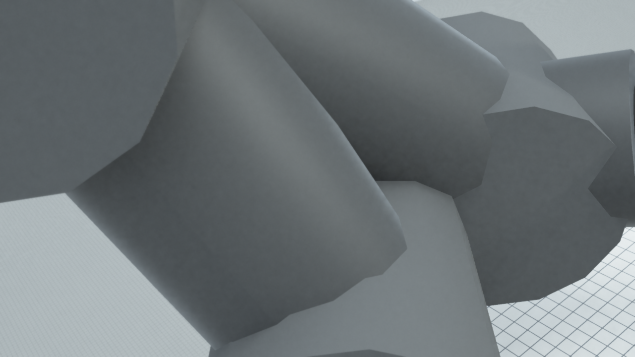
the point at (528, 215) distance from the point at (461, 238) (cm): 4.8
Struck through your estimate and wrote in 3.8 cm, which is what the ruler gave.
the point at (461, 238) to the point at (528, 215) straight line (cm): 3.8
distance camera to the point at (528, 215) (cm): 23.3
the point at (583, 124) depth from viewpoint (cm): 21.4
